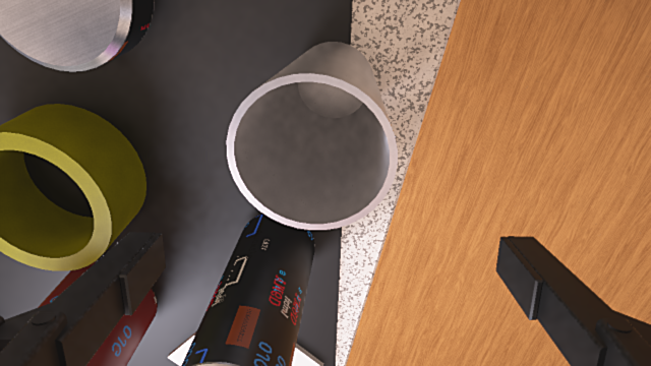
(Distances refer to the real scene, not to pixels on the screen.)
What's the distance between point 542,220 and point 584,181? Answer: 14.4 centimeters
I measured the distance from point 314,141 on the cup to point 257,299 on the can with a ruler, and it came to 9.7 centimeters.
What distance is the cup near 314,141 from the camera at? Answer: 27.5 centimeters
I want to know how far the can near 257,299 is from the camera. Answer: 26.4 centimeters
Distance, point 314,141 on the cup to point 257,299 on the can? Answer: 9.7 centimeters
